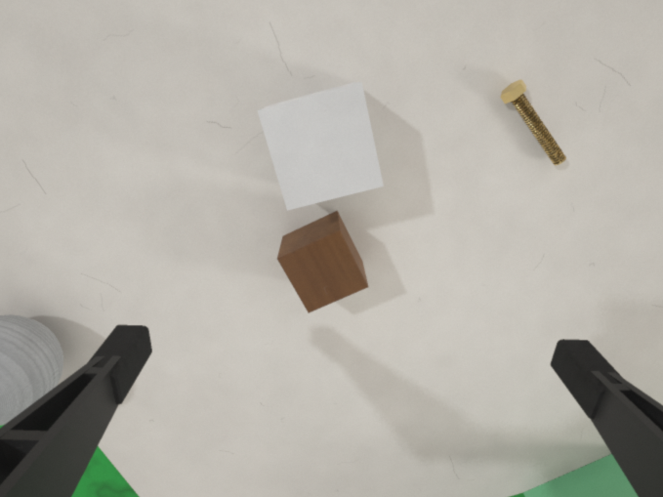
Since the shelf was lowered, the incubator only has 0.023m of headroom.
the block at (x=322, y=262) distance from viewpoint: 0.149m
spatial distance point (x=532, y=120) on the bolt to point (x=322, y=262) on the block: 0.091m
